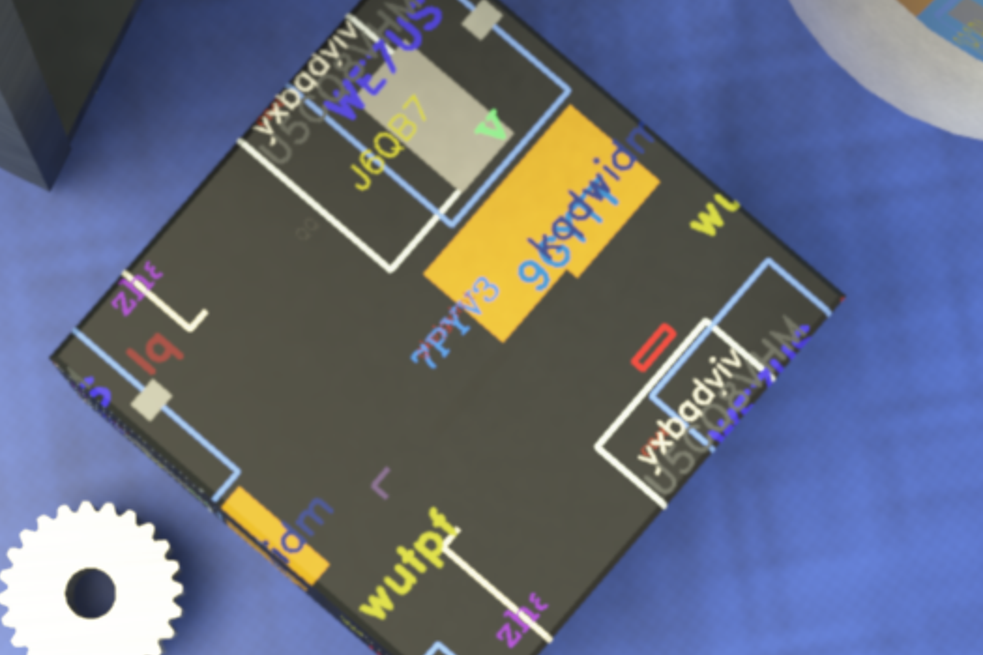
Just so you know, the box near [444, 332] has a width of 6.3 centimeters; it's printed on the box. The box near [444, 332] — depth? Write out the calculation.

Actual size = 6.3 cm (your figure)
Edge pixels: (230, 148), (658, 515)
Apparent size = √((658 - 230)² + (515 - 148)²) = 564 px
Focal length ≈ 3090 px
Depth = focal length × actual size / apparent size = 3090 × 6.3 / 564 = 34.5 cm
